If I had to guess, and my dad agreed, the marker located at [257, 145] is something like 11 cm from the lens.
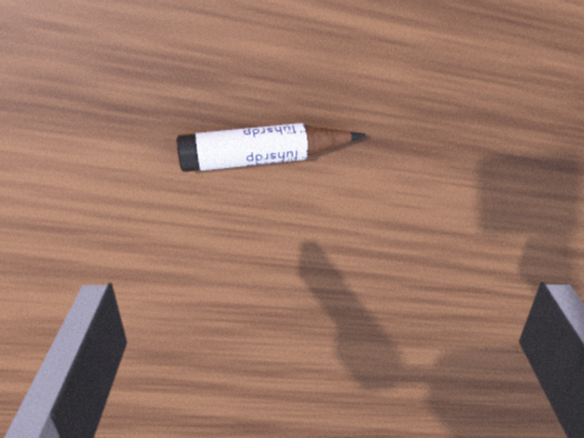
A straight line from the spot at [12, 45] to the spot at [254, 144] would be 12 cm long.
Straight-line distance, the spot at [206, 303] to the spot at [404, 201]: 13 cm.
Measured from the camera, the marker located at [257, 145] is 24 cm away.
